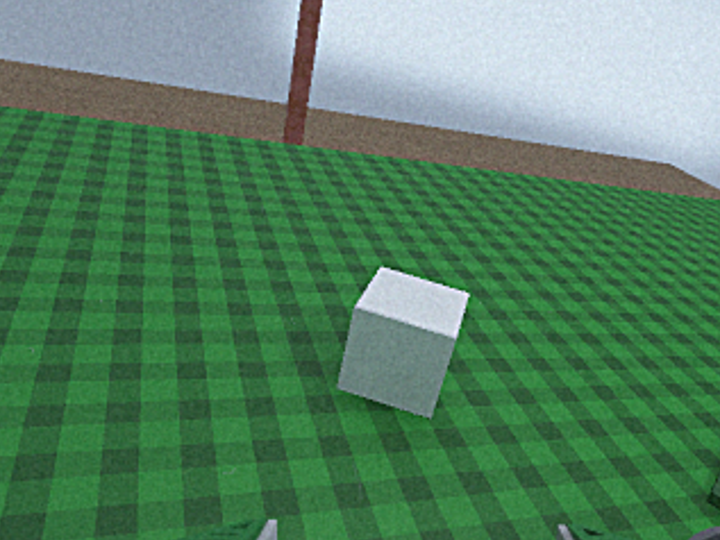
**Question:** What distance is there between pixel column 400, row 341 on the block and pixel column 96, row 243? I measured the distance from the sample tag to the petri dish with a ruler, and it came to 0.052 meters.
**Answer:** Roughly 0.214 meters

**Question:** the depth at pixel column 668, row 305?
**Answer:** Roughly 0.478 meters

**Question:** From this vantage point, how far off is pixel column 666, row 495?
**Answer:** Roughly 0.273 meters

